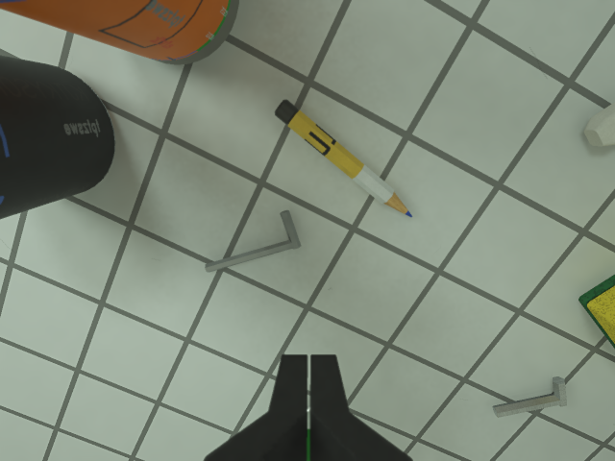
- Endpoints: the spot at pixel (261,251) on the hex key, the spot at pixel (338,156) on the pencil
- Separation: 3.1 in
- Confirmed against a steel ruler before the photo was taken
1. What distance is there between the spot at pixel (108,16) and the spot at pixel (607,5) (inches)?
9.5 in
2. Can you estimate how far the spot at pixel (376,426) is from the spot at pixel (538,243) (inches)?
7.2 in
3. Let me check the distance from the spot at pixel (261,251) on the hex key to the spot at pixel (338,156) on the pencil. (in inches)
3.1 in
